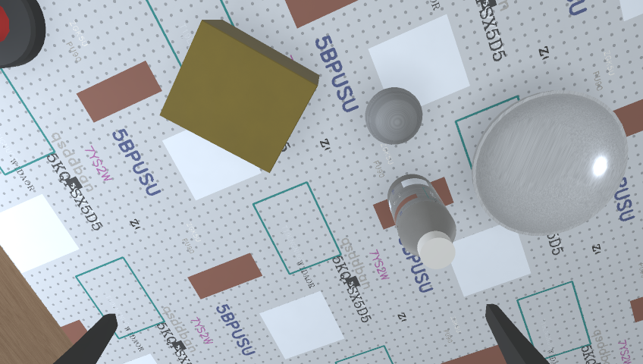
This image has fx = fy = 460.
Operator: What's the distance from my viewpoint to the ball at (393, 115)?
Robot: The camera is 17 in from the ball at (393, 115).
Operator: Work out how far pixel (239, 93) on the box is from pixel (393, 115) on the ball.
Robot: Looks like 5.7 in.
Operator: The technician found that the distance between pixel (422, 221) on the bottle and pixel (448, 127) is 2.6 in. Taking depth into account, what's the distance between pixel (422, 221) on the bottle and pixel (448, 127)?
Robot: Straight line: 2.6 in.
